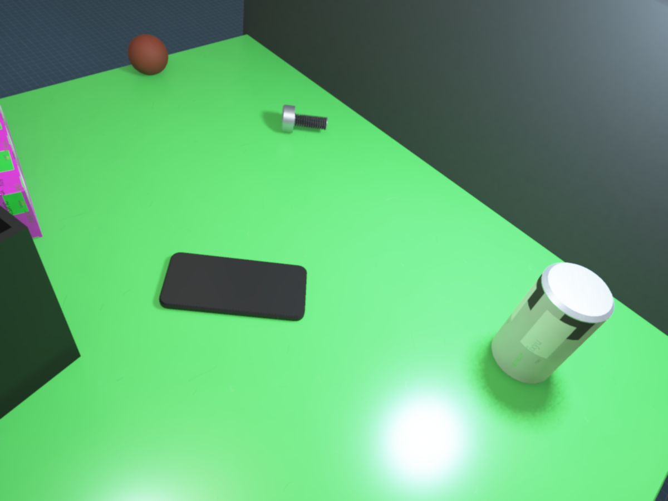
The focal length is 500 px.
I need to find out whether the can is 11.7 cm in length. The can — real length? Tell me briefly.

Around 13.2 cm, longest side.

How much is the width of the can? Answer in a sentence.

That'd be about 6.4 cm.

